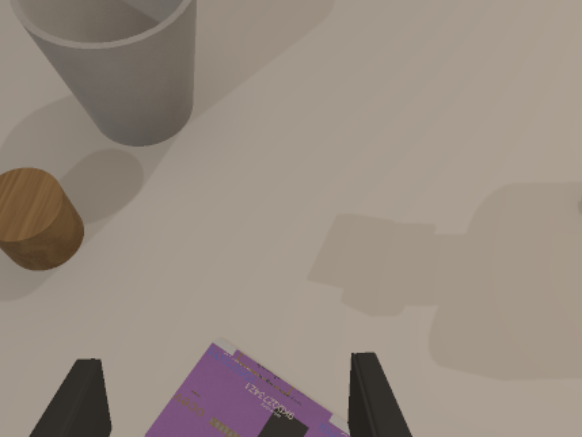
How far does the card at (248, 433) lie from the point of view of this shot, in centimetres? 20.7 cm.
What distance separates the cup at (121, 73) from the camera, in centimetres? 21.4 cm.
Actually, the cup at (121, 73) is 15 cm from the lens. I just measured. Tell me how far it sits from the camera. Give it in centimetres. 15 cm.
